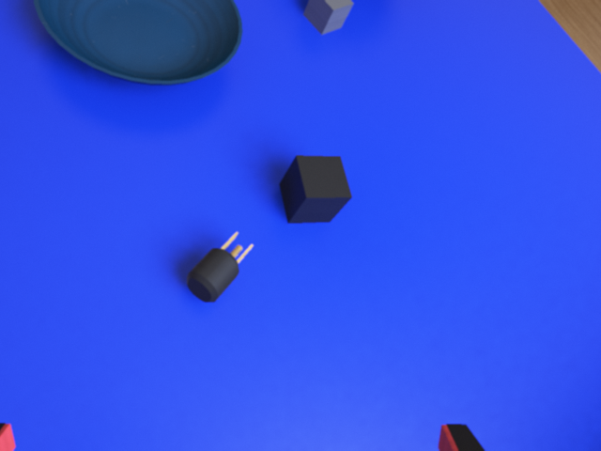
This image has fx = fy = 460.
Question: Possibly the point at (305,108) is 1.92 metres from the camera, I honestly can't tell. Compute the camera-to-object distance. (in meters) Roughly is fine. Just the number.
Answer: 0.4

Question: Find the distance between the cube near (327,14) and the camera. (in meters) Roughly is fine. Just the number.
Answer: 0.44

